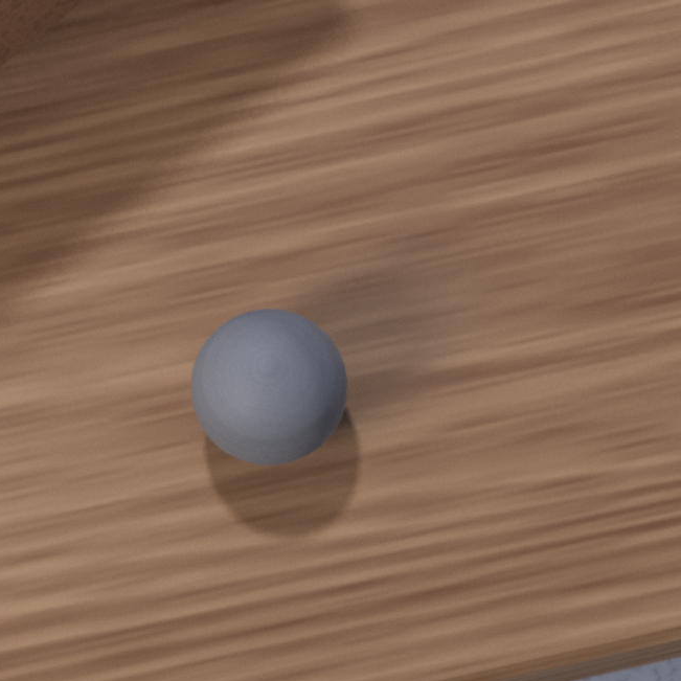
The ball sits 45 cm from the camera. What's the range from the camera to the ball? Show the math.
Depth ≈ 45.0 cm (given)
So the depth is 45.0 cm.
